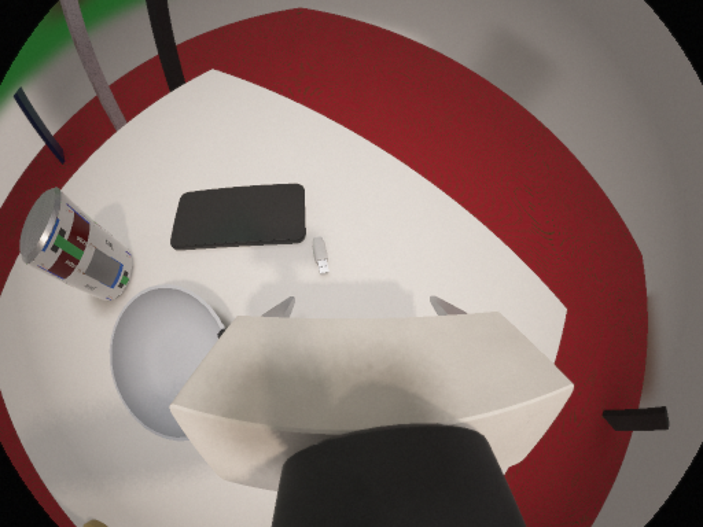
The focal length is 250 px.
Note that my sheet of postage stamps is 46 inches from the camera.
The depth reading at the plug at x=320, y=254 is 9 inches.
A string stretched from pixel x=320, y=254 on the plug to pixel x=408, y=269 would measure 3 inches.
